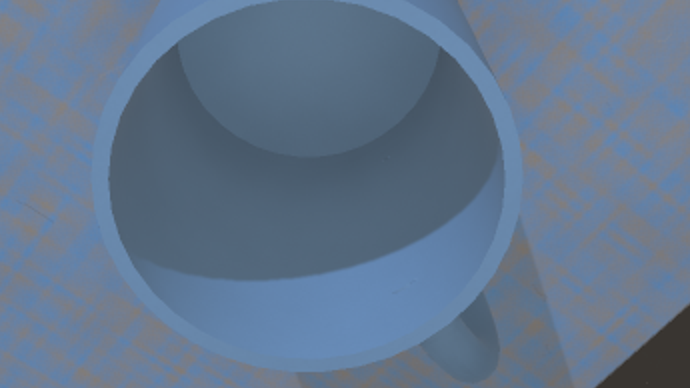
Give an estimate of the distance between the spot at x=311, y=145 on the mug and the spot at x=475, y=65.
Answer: Roughly 11.4 cm.
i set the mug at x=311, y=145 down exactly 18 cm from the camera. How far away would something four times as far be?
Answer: That comes to 72 cm.
